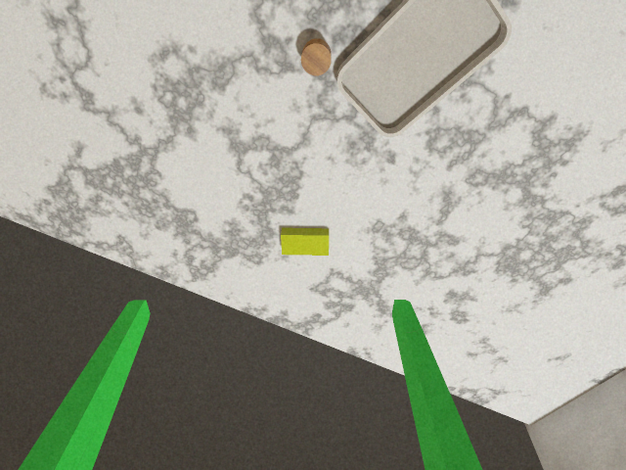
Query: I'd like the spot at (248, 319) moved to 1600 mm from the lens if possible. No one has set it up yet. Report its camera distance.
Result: 1937 mm
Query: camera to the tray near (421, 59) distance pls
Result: 379 mm
